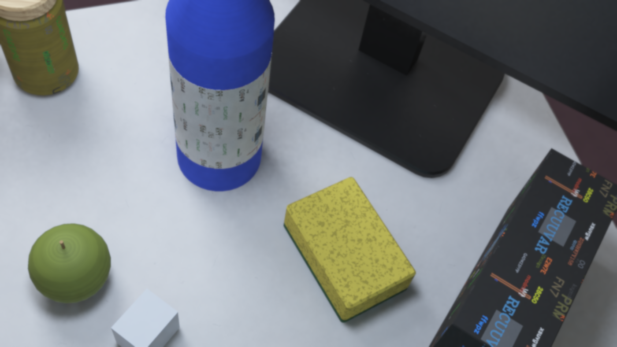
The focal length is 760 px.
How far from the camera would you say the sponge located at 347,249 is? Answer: 611 mm
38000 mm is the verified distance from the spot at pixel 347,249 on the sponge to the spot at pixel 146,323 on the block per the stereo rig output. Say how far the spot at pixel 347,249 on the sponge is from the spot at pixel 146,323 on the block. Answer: It looks closer to 168 mm, so I'd double-check that 38000 mm.
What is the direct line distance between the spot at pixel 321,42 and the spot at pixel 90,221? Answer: 285 mm
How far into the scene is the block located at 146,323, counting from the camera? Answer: 564 mm
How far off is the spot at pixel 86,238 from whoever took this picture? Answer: 574 mm
